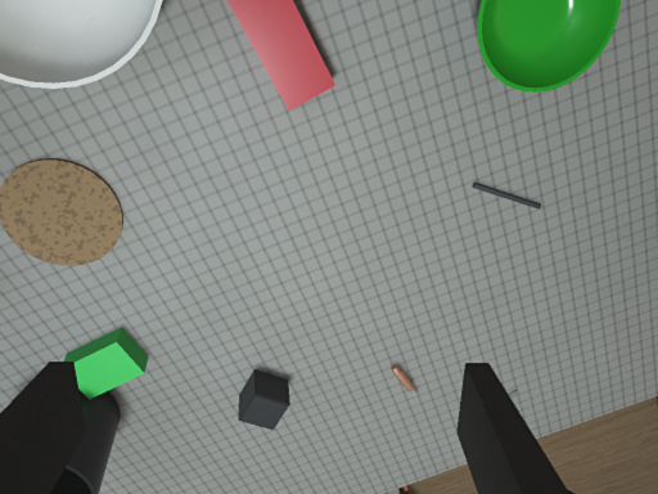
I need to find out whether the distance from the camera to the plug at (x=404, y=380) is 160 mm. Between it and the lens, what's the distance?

Its depth is about 504 mm.

